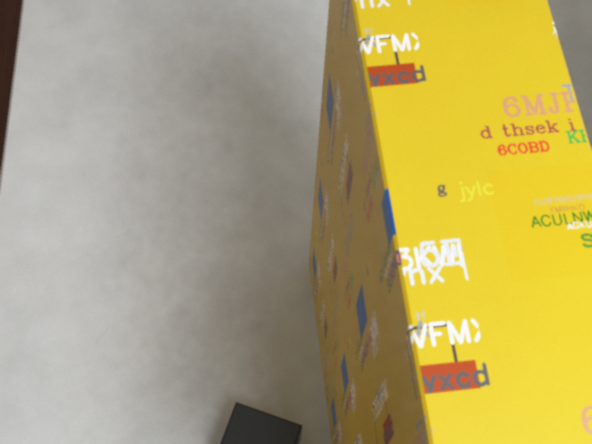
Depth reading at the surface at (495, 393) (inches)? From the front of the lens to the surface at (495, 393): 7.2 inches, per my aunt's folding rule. 7.2 inches
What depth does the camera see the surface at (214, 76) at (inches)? 21.5 inches
